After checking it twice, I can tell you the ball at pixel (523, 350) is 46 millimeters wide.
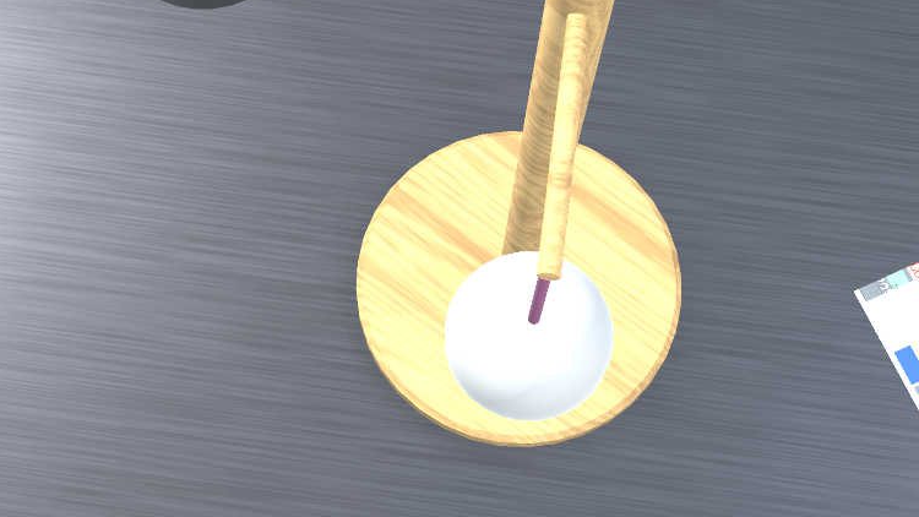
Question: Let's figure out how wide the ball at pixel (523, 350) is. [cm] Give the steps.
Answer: Physical size = 4.6 cm (as stated)
Answer: 4.6 cm
